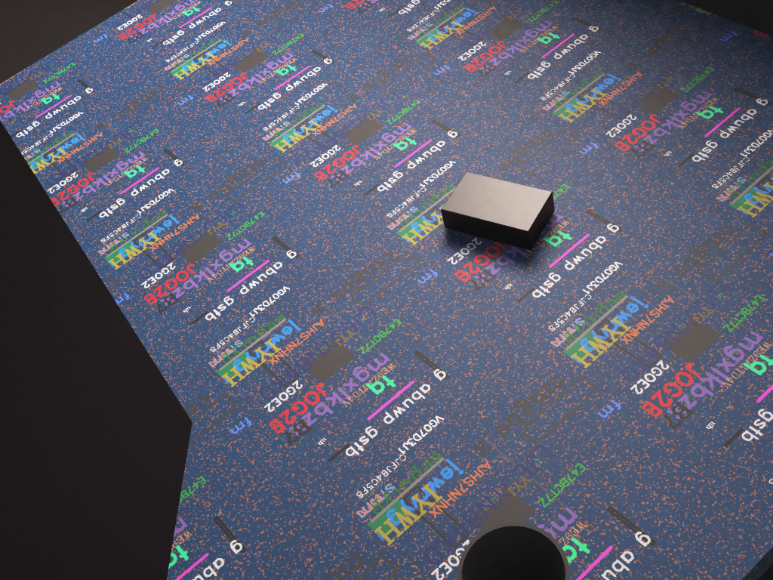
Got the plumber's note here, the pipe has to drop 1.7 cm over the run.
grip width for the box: 6.3 cm
